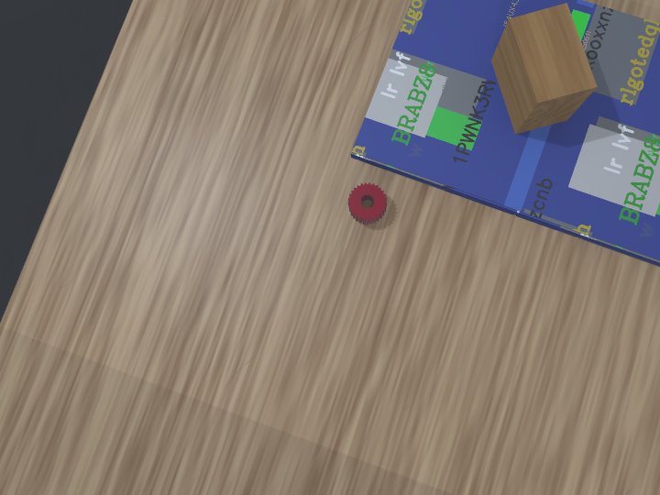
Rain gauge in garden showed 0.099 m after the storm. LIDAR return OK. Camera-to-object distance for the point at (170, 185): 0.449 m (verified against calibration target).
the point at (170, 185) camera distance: 0.449 m
